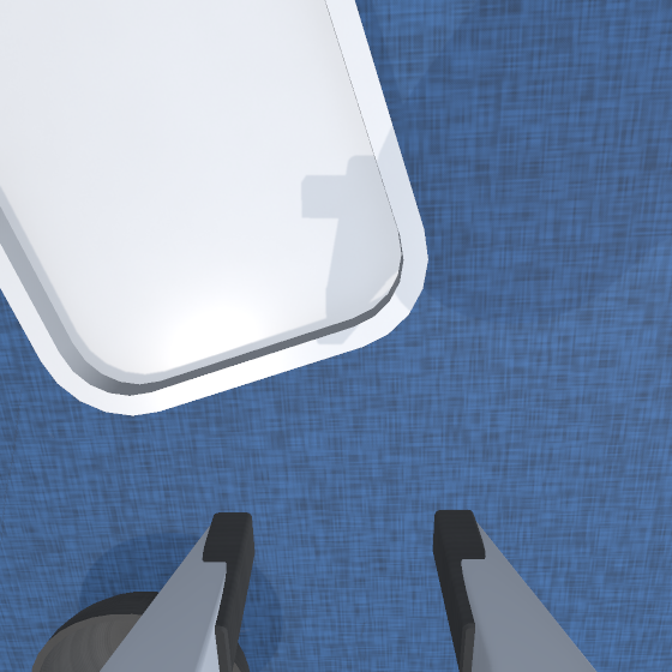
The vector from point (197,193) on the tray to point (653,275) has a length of 150 millimeters.
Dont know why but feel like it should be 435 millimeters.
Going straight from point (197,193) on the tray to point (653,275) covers 150 millimeters.
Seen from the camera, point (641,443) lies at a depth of 209 millimeters.
